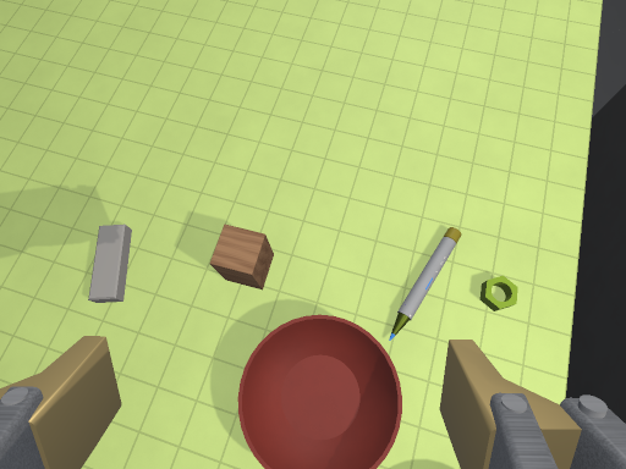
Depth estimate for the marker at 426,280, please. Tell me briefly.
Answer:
Looks like 346 mm.
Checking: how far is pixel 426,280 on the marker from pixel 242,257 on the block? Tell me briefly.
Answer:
About 157 mm, straight-line.
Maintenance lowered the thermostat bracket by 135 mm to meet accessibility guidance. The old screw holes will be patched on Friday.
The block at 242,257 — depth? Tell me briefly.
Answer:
It's about 316 mm away.
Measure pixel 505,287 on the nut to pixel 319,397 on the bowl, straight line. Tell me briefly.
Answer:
I get 184 mm.
